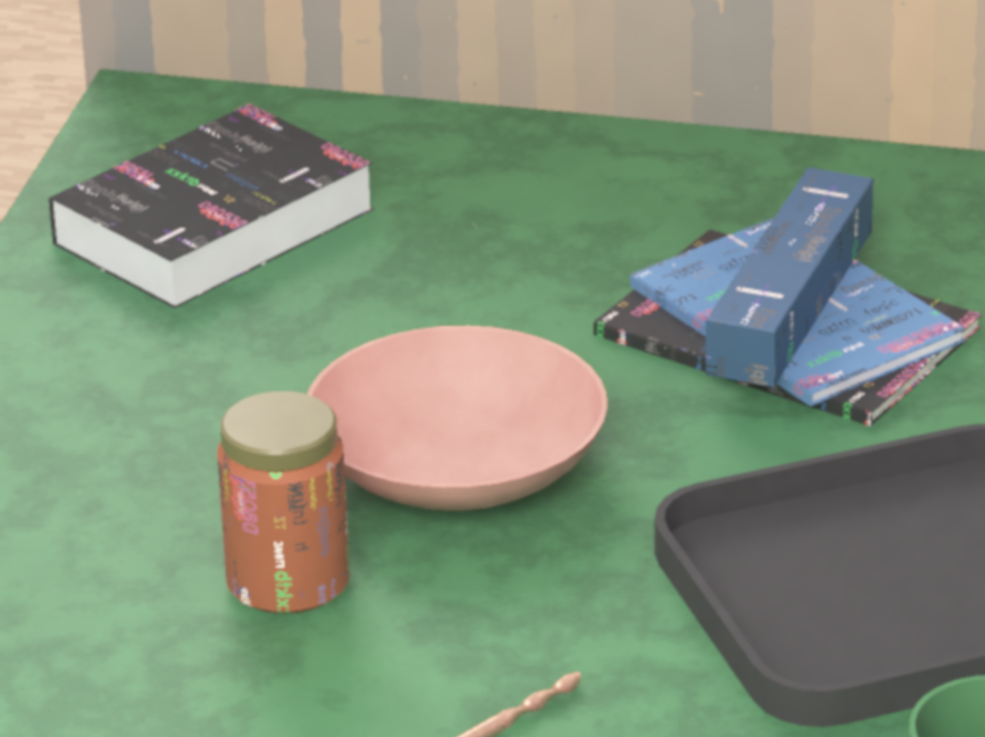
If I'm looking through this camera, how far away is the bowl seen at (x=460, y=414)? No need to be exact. Somewhere near 271 centimetres.
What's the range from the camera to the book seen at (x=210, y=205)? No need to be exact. The book seen at (x=210, y=205) sits about 287 centimetres away.
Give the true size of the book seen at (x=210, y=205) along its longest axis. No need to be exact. Looks like 19 centimetres.
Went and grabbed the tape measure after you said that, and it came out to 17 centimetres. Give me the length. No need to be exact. It's 17 centimetres long.
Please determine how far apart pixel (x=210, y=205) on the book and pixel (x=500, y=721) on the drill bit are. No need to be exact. I get 52 centimetres.
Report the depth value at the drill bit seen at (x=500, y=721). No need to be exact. It's 223 centimetres away.
